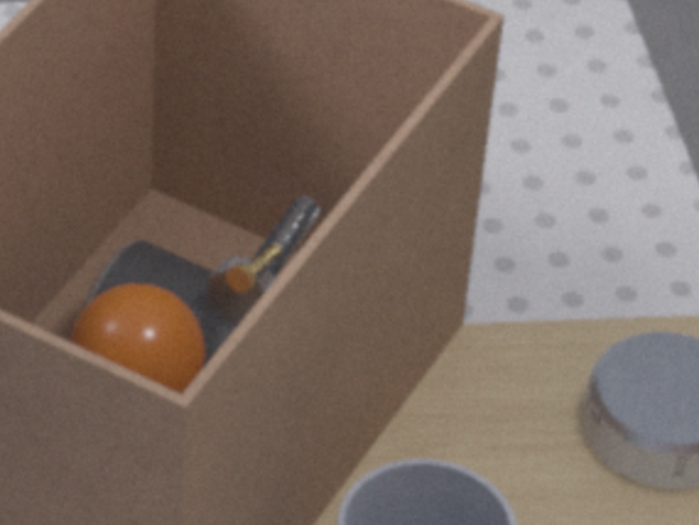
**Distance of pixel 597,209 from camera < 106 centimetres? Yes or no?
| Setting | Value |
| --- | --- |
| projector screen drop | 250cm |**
No.

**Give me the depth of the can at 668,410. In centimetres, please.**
150

